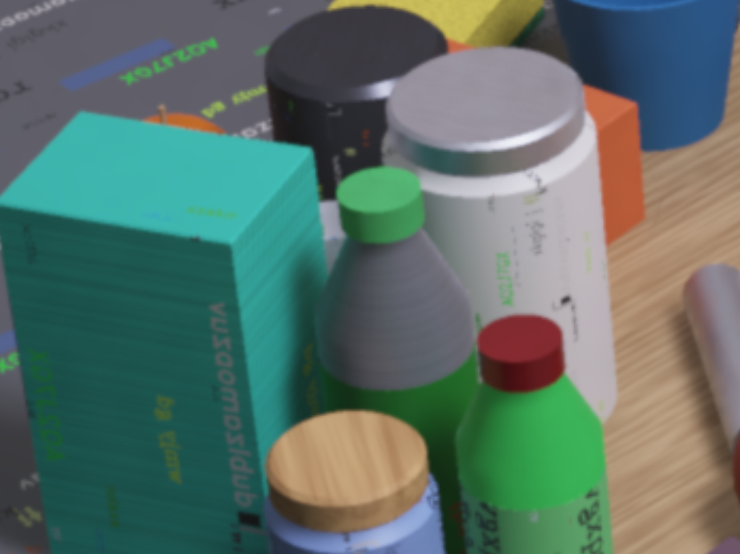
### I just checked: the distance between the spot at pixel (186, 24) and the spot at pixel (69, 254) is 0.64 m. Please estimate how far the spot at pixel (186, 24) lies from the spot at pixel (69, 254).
0.64 m.

